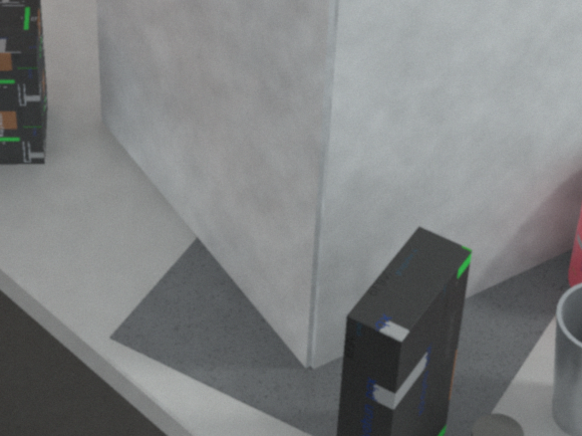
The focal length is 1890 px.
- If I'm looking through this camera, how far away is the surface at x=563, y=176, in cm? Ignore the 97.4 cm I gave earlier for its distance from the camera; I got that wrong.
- 136 cm.
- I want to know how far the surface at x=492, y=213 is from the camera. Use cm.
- 133.9 cm.
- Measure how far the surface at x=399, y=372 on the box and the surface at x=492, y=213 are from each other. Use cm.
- 23.5 cm.
